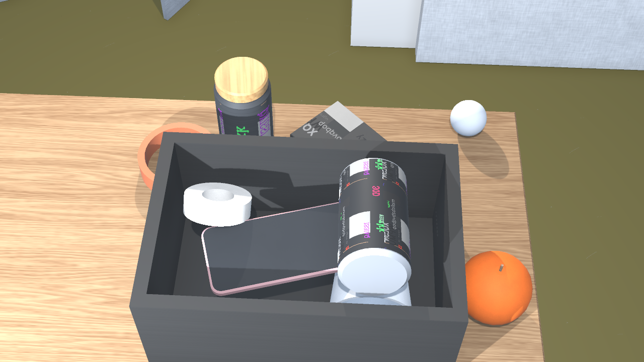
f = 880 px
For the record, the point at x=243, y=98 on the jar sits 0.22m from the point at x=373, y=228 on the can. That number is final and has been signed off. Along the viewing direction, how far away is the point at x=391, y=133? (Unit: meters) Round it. 1.03
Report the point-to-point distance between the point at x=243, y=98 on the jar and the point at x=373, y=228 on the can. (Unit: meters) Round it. 0.22
